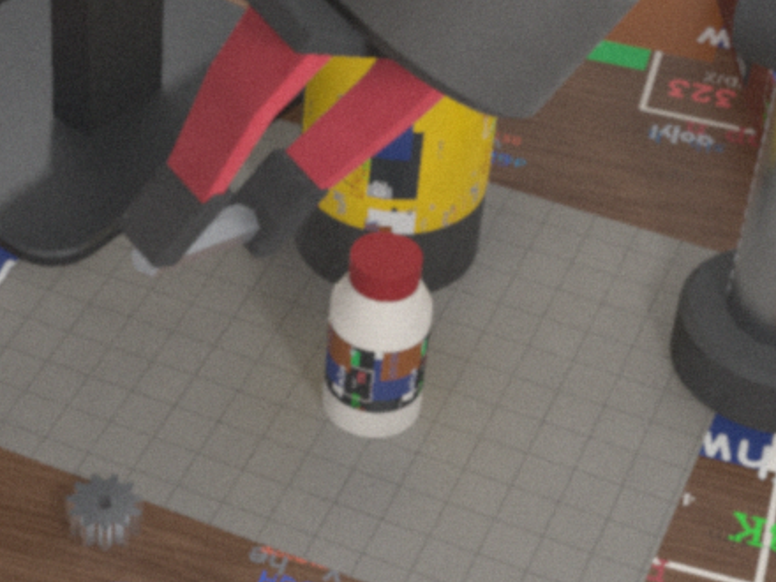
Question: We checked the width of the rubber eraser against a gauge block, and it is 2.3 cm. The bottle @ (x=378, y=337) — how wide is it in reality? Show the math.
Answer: Depth ≈ 99.4 cm
Edge pixels: (328, 329), (428, 339)
Apparent span = √((428 - 328)² + (339 - 329)²) = 100 px
Focal length ≈ 2350 px
Physical span = depth · apparent span / focal length = 99.4 · 100 / 2350 = 4.2 cm
